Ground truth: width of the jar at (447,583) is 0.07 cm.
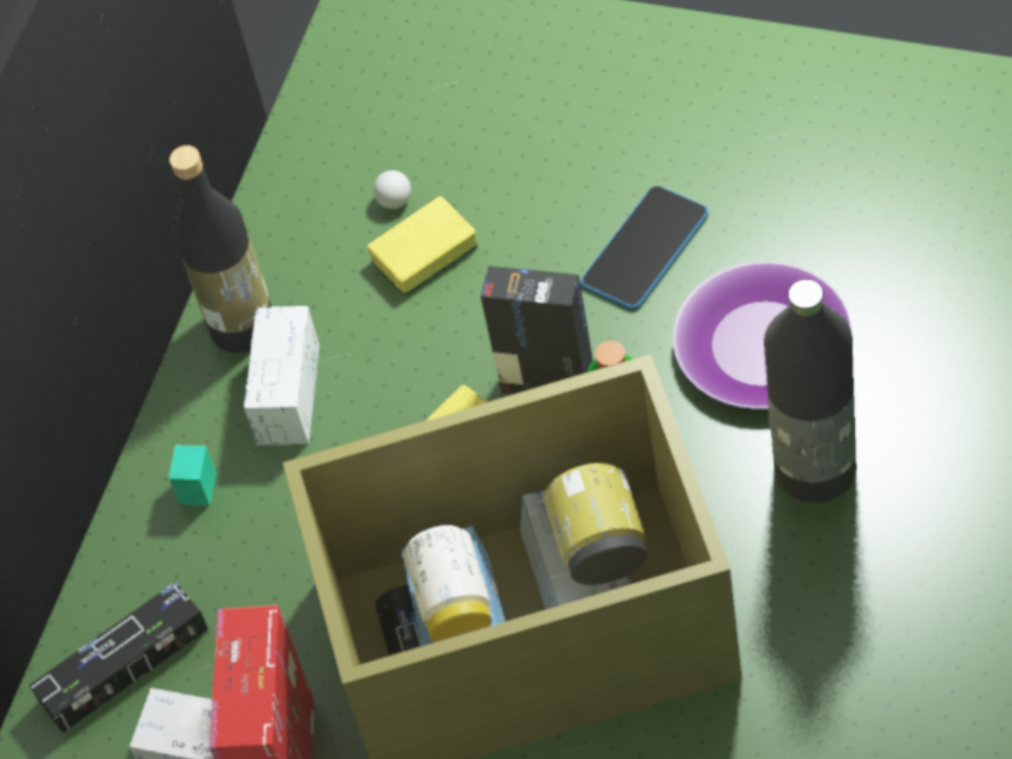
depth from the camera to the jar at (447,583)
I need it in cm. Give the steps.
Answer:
0.07 cm can't be right, so I'll go by the picture.
Actual size: about 6.6 cm
Opposite edges: (415, 591), (480, 571)
Size in the image = sqrt((480 - 415)^2 + (591 - 571)^2) = 68 px
Focal length: about 2830 px
Distance from the camera = focal length * actual size / size in the image = 2830 * 6.6 / 68 = 274.7 cm
